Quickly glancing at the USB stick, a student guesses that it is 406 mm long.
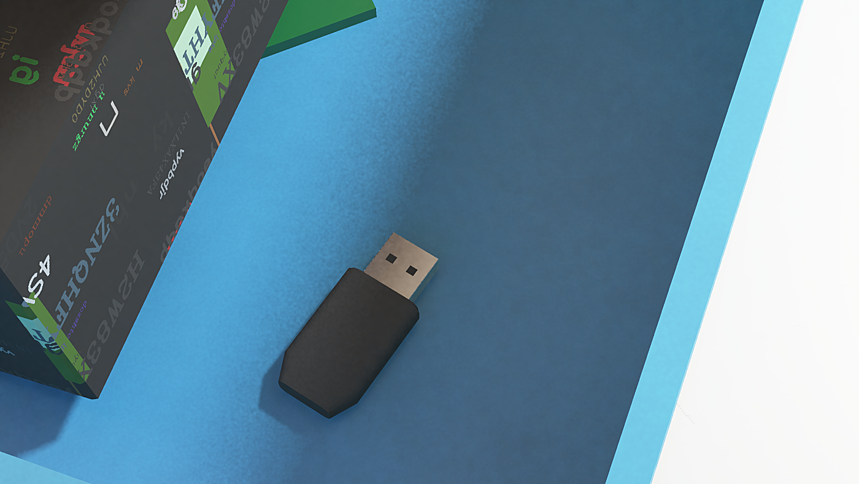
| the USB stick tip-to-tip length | 42 mm |
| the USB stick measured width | 18 mm |
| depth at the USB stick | 348 mm |
